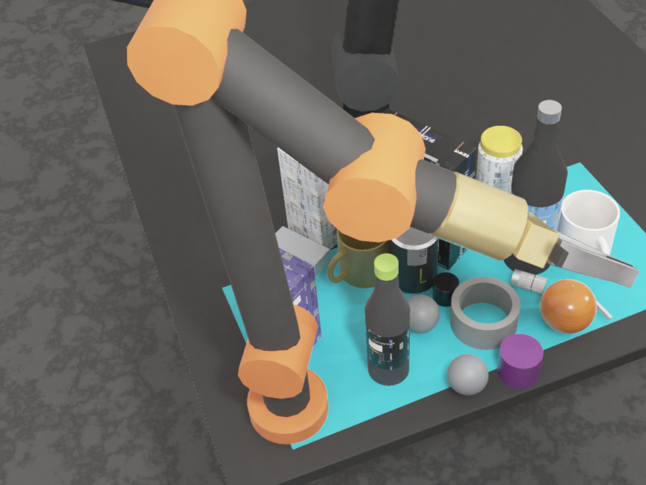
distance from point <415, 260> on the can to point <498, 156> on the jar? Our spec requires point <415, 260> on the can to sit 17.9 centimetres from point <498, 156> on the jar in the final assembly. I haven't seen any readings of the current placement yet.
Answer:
22.1 centimetres.
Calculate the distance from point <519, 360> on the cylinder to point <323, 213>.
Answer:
37.3 centimetres.
